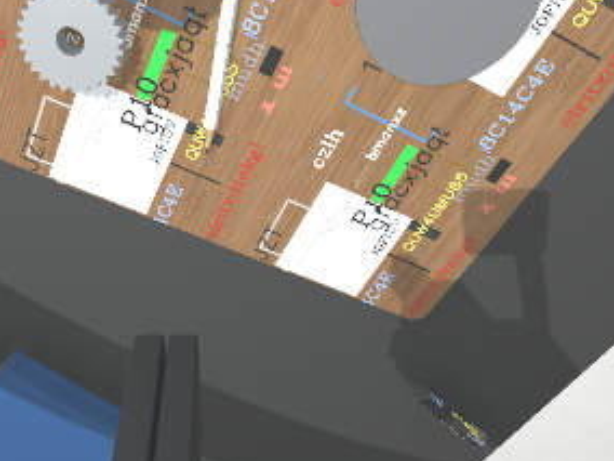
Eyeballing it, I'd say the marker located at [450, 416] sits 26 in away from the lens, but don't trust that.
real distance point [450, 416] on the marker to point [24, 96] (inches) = 16.4
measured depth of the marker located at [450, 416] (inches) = 19.4
